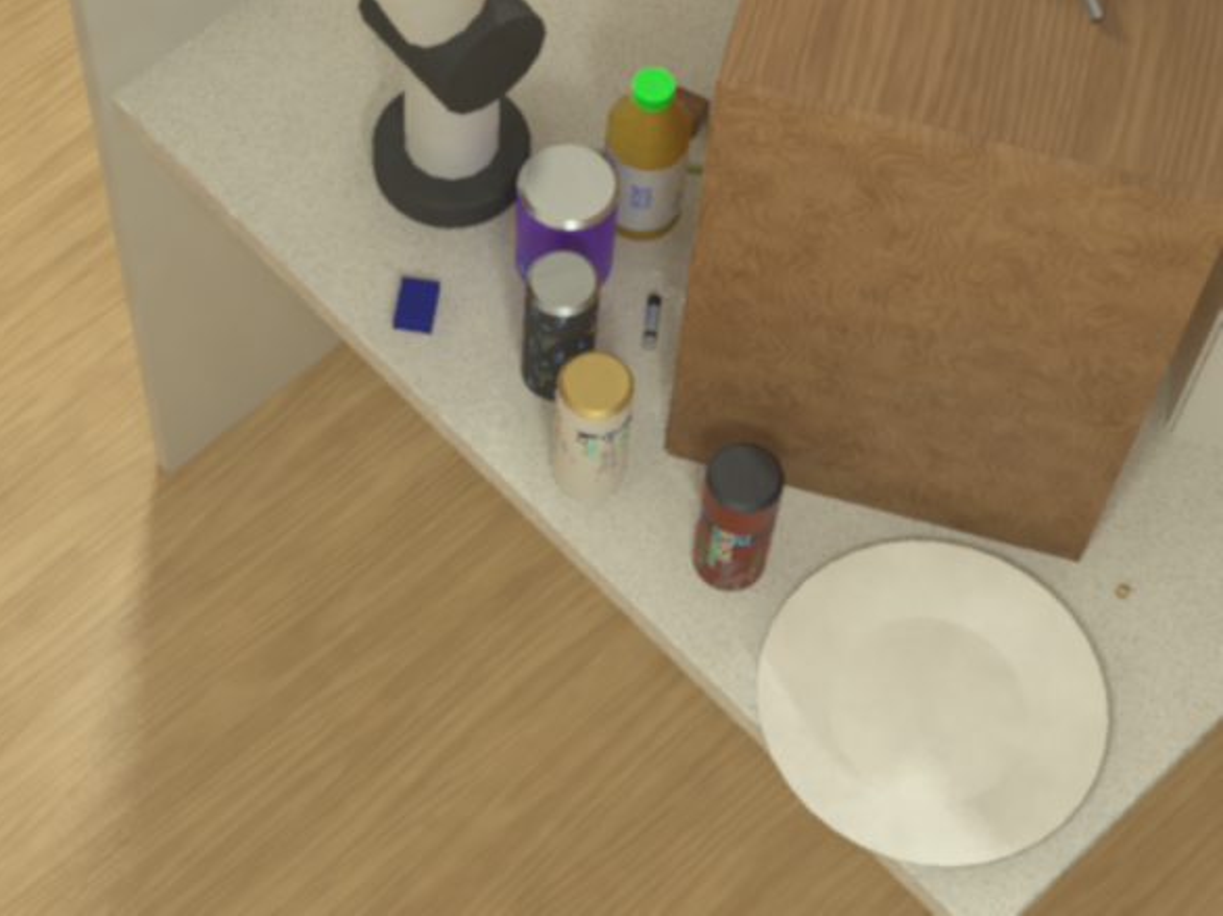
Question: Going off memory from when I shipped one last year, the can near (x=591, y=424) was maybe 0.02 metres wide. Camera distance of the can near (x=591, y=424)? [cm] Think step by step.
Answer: Real size ≈ 5.0 cm
Endpoints: (556, 422), (628, 429)
Size in the image = √((628 − 556)² + (429 − 422)²) = 72 px
Focal length ≈ 2830 px
Distance = focal length × real size ÷ size in the image = 2830 × 5.0 ÷ 72 = 196.5 cm
